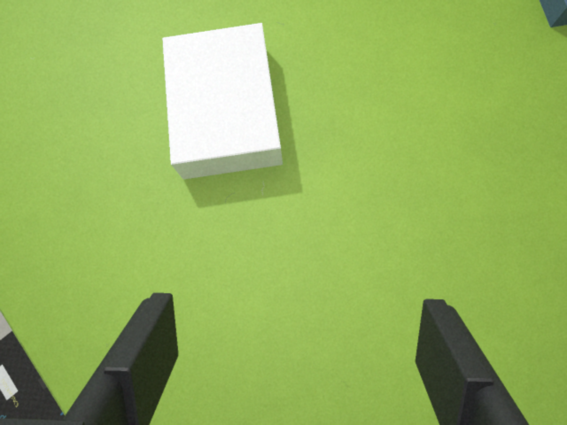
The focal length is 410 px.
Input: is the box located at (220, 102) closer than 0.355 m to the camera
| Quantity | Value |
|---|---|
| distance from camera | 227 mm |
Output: yes
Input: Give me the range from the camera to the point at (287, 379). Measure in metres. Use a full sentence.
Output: The point at (287, 379) has a depth from the camera of 0.208 m.
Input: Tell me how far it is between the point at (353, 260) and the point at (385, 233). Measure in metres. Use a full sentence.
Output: Taking depth into account, the point at (353, 260) and the point at (385, 233) are 0.024 m apart.
